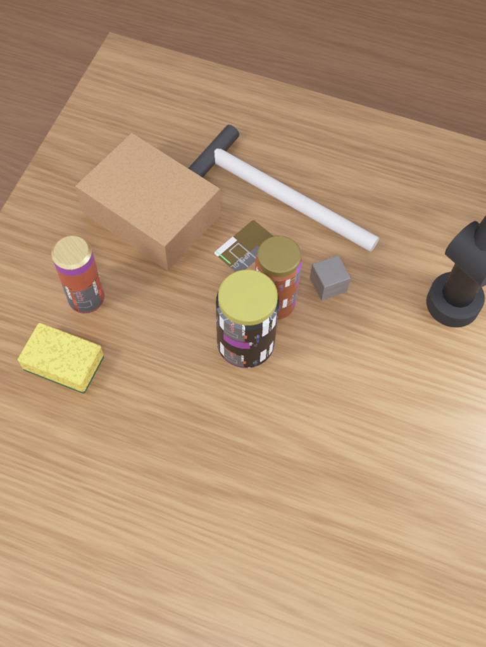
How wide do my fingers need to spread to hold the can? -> About 2 in
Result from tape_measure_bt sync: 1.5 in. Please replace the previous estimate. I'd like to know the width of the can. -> 1.5 in
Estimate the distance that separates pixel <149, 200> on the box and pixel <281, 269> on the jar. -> About 7.3 in
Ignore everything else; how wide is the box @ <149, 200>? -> About 5.4 in
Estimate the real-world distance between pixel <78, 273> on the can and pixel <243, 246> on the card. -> About 7.9 in
